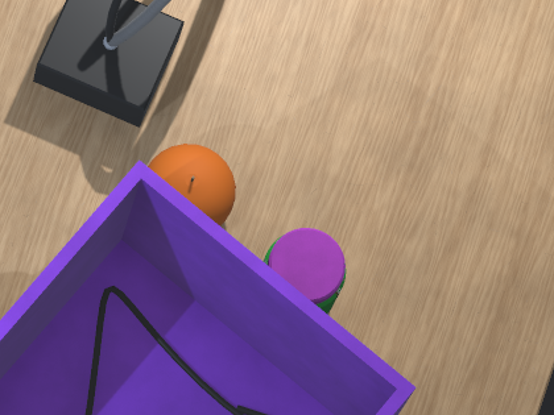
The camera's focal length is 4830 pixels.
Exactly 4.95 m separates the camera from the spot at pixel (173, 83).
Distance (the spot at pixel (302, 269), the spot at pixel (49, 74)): 0.35 m
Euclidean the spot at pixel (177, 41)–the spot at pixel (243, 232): 0.21 m
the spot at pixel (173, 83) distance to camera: 4.95 m
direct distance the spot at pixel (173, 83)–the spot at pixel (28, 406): 0.37 m
